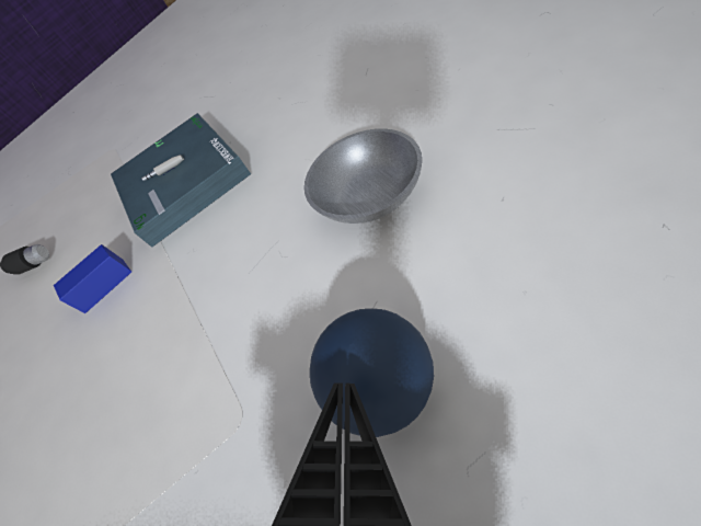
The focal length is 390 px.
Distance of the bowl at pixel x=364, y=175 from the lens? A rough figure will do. 11 inches or so.
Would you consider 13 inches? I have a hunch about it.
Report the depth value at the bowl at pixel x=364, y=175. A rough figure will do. It's about 11 inches away.
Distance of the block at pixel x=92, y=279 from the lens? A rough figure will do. Close to 12 inches.
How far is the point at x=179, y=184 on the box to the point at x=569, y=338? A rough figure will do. 12 inches
